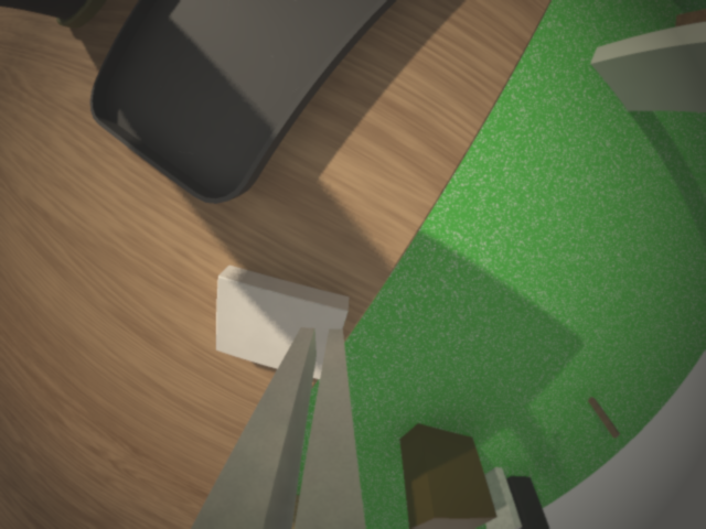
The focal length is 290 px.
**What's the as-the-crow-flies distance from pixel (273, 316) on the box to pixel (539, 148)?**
1.18 m.

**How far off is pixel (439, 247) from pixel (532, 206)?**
0.44 m.

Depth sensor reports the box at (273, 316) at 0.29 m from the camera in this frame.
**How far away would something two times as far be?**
0.58 m.

